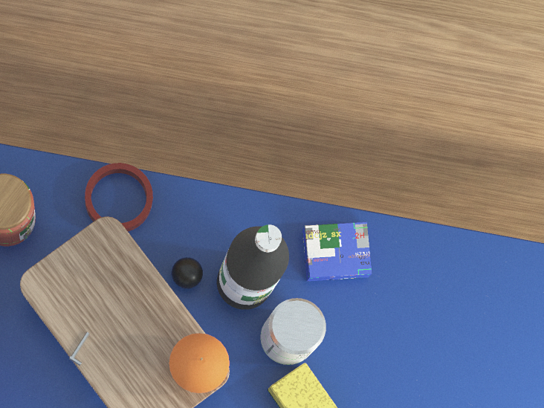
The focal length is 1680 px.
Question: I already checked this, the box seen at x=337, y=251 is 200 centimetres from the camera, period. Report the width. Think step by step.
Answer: Distance from the camera ~ 200.0 cm (as stated)
Endpoints: (304, 253), (369, 249)
Size in the image = sqrt((369 - 304)**2 + (253 - 249)**2) = 65 px
Real size = distance from the camera * size in the image / focal length = 200.0 * 65 / 1680 = 7.7 cm
